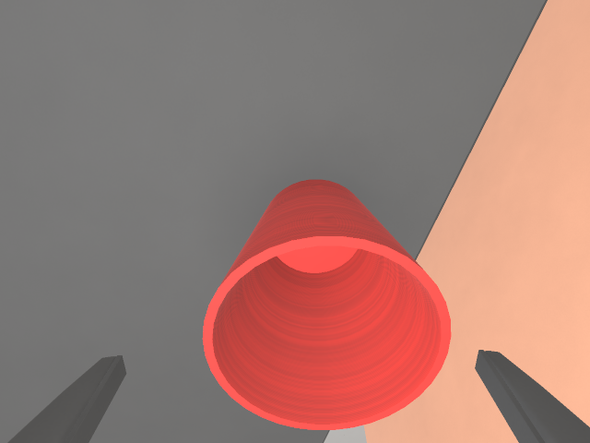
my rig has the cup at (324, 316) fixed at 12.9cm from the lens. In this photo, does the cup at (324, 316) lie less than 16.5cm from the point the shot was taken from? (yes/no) Yes
